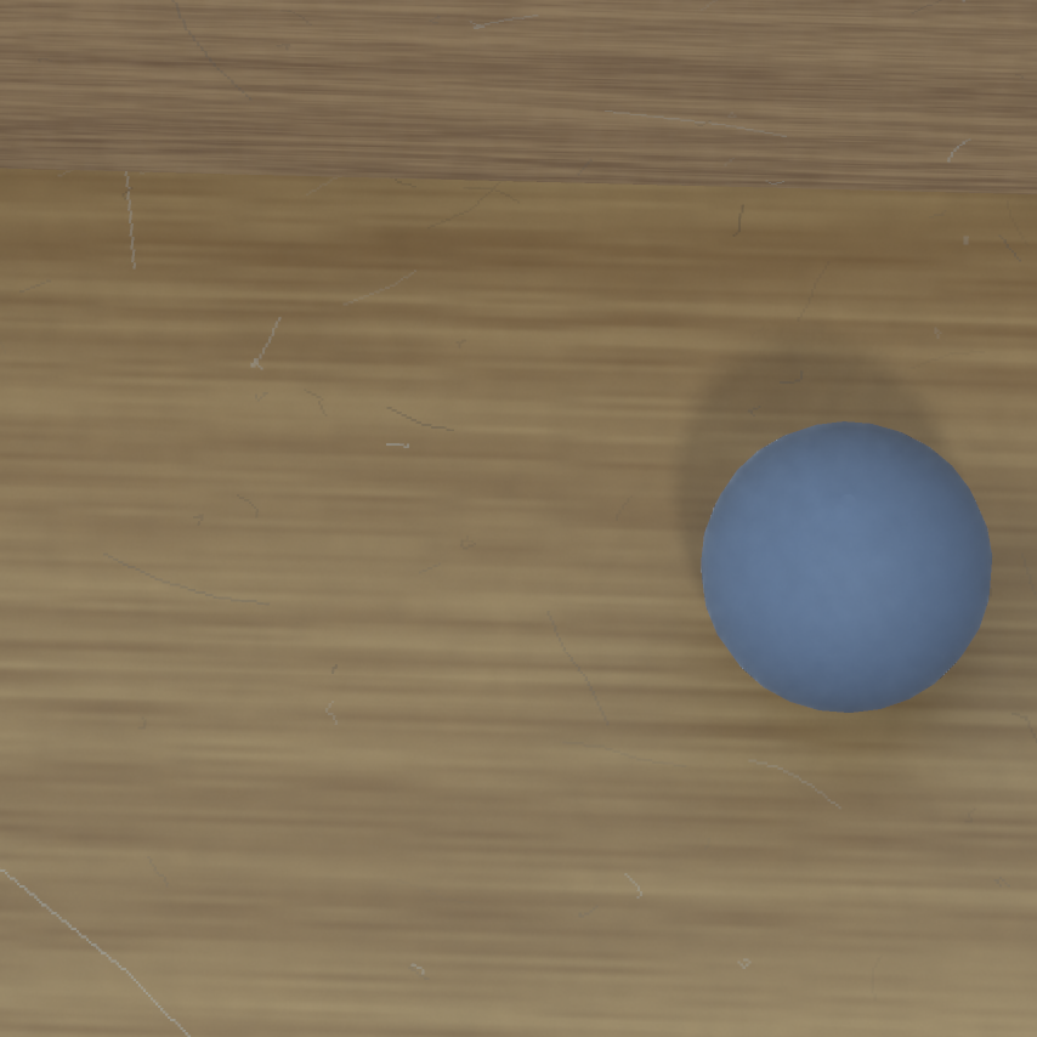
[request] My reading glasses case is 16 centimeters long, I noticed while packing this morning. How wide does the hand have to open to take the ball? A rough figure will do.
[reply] 6 centimeters.
